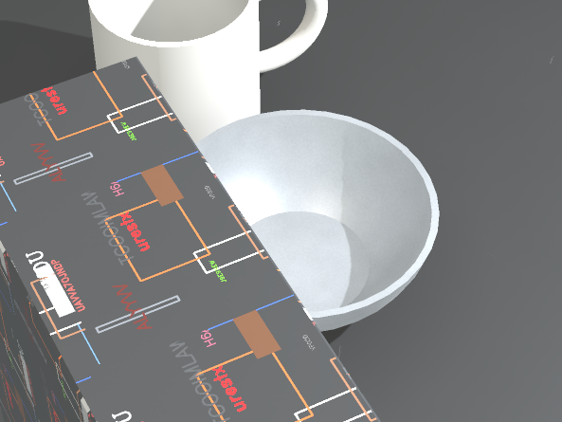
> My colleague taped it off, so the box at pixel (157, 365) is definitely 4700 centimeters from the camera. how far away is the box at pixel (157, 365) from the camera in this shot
That 4700 centimeters doesn't fit this picture. I'd estimate 38.6 centimeters.
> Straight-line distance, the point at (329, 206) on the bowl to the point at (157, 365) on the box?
33.1 centimeters
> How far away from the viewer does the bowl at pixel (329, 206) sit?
71 centimeters
